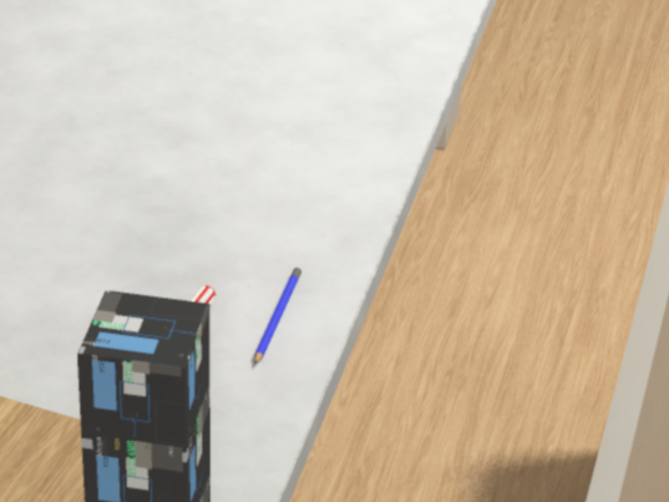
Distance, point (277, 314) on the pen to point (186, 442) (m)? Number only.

0.34

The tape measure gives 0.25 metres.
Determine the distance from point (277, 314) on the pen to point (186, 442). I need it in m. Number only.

0.25

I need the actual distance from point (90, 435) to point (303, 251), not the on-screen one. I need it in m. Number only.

0.33

